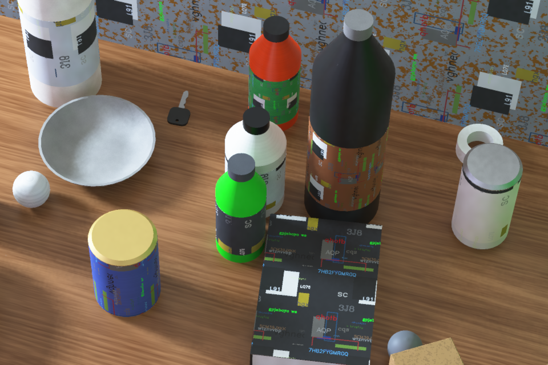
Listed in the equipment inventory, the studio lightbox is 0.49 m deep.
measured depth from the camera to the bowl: 1.89 m
